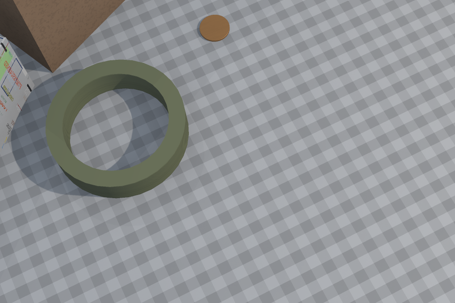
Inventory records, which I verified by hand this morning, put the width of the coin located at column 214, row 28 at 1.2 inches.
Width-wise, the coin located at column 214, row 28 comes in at 1.2 inches.
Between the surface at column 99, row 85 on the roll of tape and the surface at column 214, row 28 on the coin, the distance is 5.2 inches.
